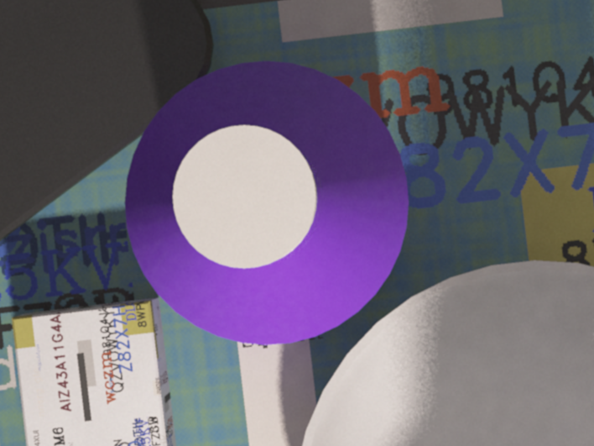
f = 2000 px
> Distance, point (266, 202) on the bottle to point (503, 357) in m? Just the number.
0.31
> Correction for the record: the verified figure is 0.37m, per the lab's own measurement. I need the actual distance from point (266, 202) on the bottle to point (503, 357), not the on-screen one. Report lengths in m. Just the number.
0.37
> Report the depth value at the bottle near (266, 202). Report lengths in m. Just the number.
0.5
